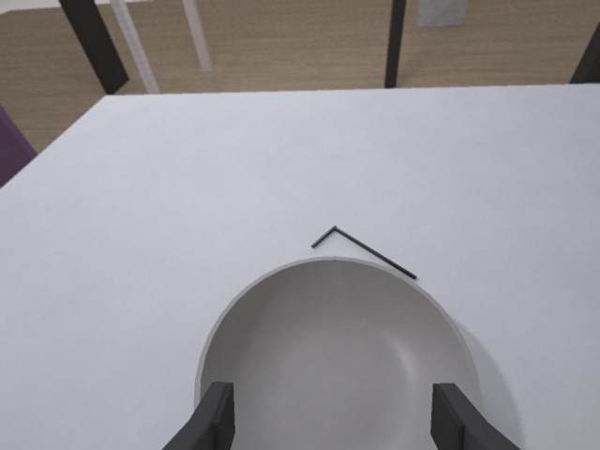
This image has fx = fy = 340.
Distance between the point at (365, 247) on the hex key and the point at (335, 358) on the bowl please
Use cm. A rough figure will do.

9 centimeters

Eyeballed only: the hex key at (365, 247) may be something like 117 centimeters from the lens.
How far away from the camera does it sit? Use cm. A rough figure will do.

26 centimeters

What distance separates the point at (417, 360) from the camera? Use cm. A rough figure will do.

19 centimeters

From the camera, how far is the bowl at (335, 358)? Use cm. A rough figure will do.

20 centimeters

